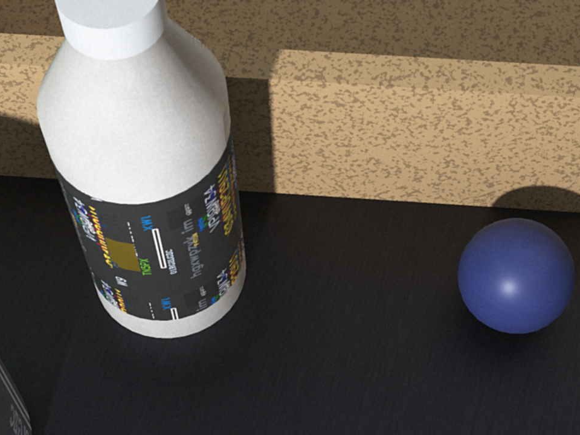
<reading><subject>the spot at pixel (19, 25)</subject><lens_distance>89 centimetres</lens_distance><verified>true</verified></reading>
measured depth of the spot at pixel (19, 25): 89 centimetres.
